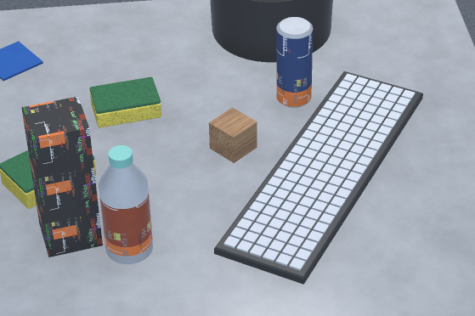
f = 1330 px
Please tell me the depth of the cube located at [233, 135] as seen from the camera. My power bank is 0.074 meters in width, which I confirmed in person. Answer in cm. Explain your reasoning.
Real size ≈ 7.6 cm
Edge pixels: (211, 149), (254, 120)
Size in pixels = sqrt((254 - 211)^2 + (149 - 120)^2) = 52 px
Depth = focal length * real size / size in pixels = 1330 * 7.6 / 52 = 194.4 cm
